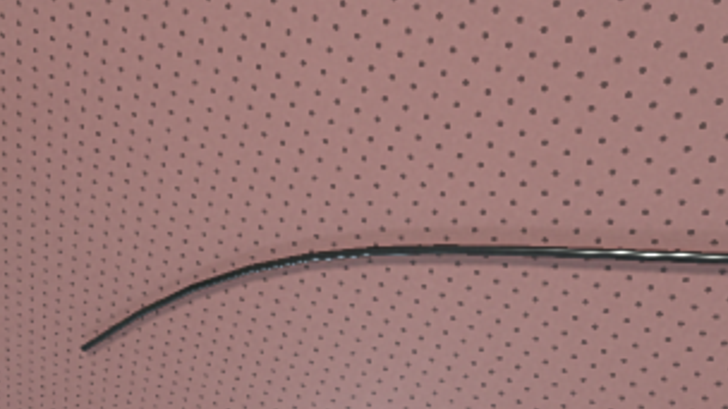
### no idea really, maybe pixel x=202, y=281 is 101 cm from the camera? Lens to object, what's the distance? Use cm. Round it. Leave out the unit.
26

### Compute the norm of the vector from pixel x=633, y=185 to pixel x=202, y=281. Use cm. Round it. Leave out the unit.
18

